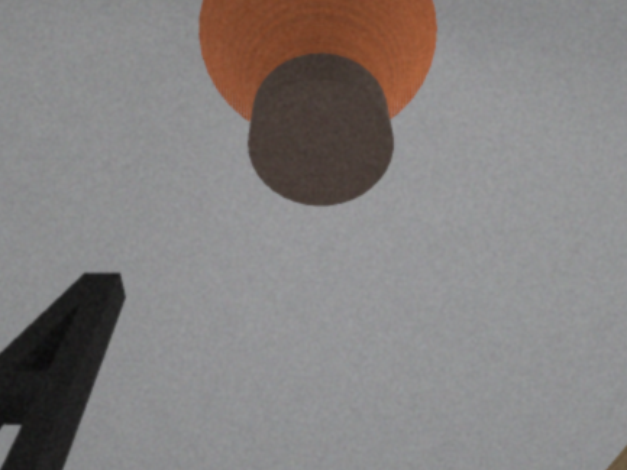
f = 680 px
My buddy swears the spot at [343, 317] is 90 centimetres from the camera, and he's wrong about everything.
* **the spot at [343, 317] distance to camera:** 43 centimetres
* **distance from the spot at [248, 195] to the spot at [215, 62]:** 19.7 centimetres
